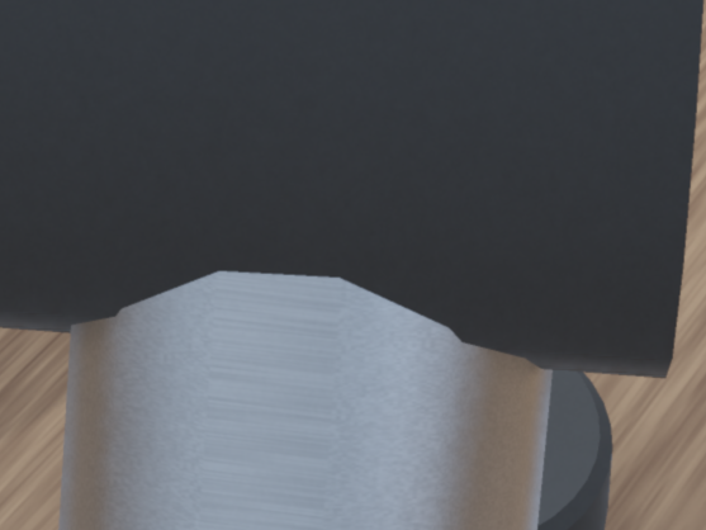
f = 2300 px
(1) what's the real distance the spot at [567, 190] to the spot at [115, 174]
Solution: 52 mm.
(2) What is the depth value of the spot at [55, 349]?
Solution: 785 mm.
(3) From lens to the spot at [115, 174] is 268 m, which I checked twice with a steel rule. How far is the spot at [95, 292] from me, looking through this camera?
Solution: 283 mm.
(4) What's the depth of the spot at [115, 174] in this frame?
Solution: Roughly 268 mm. The 268 m figure must have the wrong number or unit.
